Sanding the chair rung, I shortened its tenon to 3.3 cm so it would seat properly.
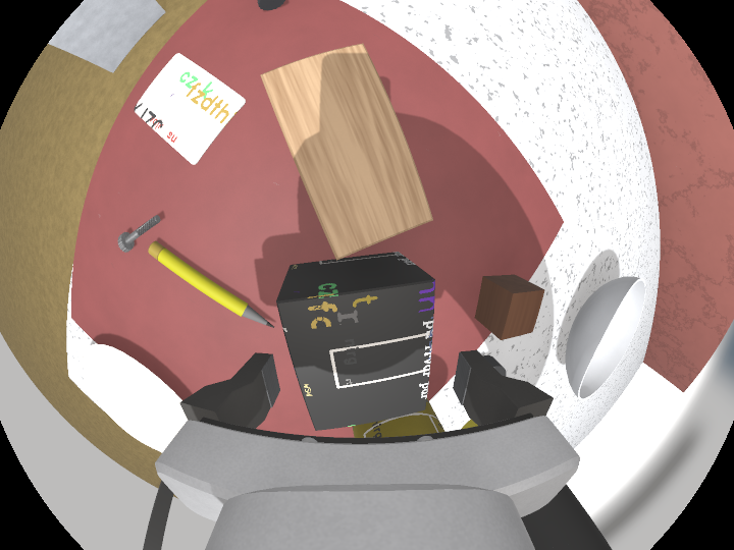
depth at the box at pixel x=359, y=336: 11.3 cm
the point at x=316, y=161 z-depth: 8.5 cm
